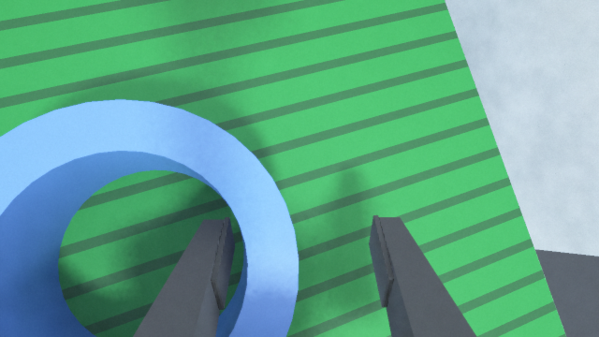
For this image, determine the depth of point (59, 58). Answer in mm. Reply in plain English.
Maybe 157 mm.

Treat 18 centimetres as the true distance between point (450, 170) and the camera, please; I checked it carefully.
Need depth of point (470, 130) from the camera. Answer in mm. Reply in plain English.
The camera is 185 mm from point (470, 130).

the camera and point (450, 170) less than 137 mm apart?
no

